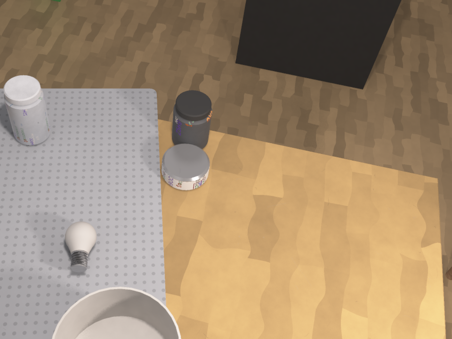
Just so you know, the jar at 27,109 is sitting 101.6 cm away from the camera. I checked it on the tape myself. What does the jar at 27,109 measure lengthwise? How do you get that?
Distance = 101.6 cm (as stated)
Edges: (18, 76), (35, 144)
Apparent size = √((35 - 18)² + (144 - 76)²) = 70 px
Focal length ≈ 580 px
Real size = distance · apparent size / focal length = 101.6 · 70 / 580 = 12.3 cm
